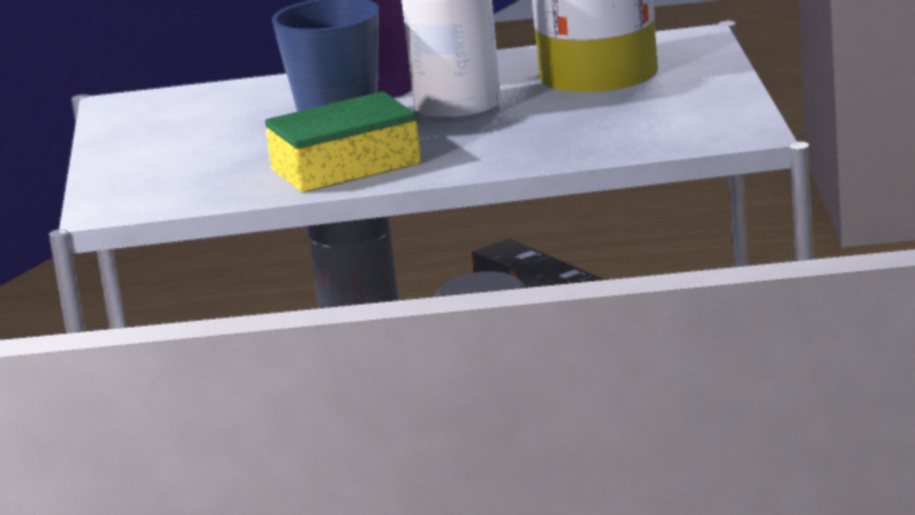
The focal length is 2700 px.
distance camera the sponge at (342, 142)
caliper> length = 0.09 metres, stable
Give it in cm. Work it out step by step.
Real size = 9.0 cm, as given
Edges: (269, 159), (416, 125)
Size in the image = √((416 - 269)² + (159 - 125)²) = 151 px
Distance from the camera = focal length × real size / size in the image = 2700 × 9.0 / 151 = 160.9 cm
